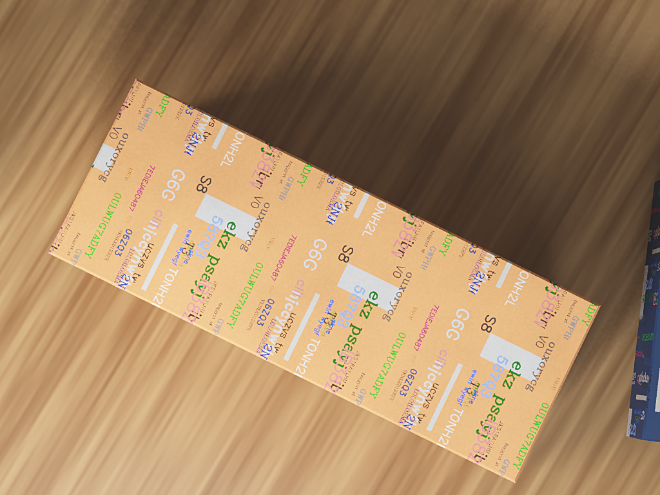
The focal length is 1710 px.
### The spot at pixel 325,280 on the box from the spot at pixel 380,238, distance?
23 millimeters

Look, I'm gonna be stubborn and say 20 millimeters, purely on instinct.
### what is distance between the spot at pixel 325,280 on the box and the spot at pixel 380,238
23 millimeters

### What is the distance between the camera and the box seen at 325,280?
575 millimeters

